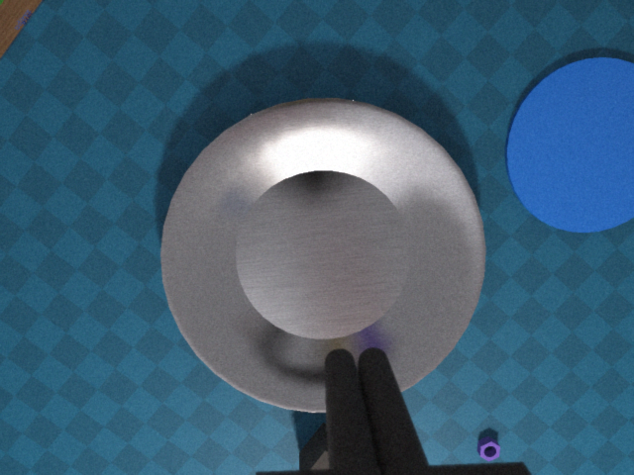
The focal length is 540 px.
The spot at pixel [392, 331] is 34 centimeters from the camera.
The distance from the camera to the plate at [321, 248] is 33.2 centimeters.
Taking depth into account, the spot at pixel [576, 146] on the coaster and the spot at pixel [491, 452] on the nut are 20.7 centimeters apart.
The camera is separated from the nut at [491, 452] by 36.6 centimeters.
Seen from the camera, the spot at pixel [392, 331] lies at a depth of 34 centimeters.
